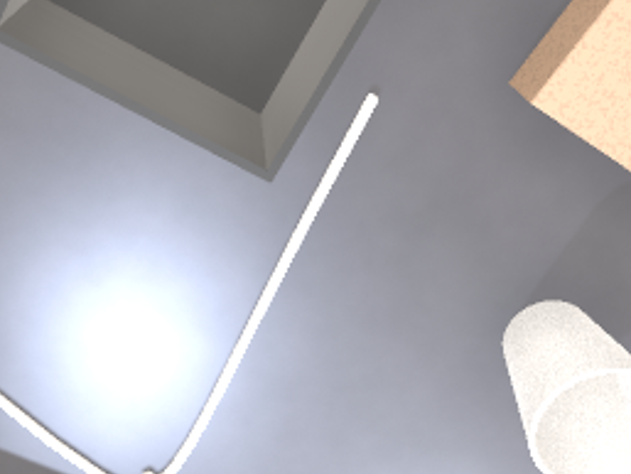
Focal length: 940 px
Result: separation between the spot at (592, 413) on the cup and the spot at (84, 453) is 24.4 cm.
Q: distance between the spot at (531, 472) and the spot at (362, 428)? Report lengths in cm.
About 9.3 cm.
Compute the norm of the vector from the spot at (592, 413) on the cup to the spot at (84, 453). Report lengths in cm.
24.4 cm.
